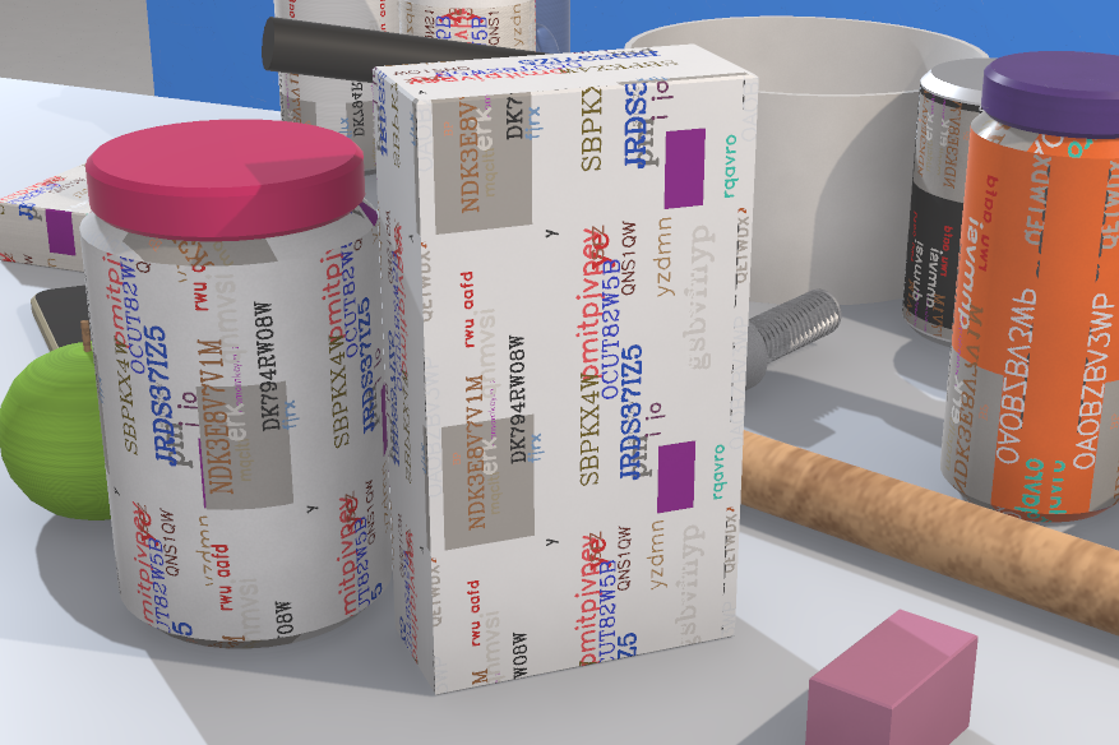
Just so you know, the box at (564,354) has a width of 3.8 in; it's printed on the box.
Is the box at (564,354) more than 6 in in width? no
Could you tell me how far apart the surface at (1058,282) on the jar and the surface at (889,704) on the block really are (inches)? 7 in
